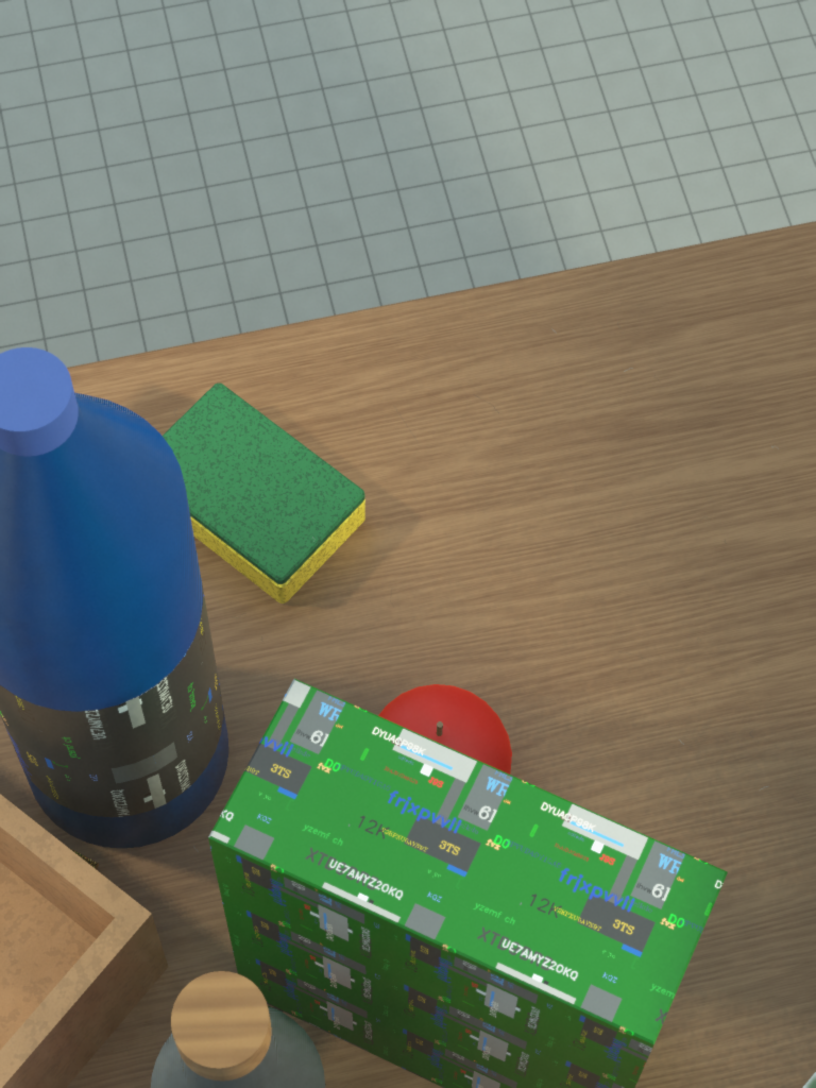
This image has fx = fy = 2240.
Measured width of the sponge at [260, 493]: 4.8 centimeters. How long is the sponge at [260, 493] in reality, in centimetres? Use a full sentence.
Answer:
The overall length of the sponge at [260, 493] works out to 7.1 centimeters.
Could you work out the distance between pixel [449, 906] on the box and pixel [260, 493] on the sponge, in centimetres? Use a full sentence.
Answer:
A string stretched from pixel [449, 906] on the box to pixel [260, 493] on the sponge would measure 23.6 centimeters.
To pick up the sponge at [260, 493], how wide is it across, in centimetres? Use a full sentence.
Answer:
The sponge at [260, 493] has a width of 4.8 centimeters.
